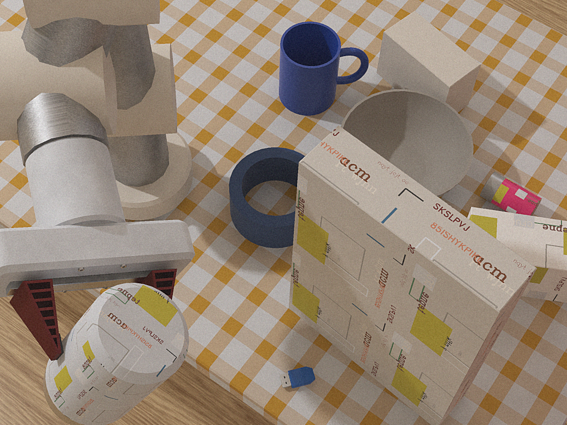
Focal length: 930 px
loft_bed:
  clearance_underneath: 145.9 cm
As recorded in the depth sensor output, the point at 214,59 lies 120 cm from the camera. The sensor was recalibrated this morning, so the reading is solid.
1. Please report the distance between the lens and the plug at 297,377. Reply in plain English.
Measured from the camera, the plug at 297,377 is 97.4 cm away.
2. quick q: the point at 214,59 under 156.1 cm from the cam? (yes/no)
yes
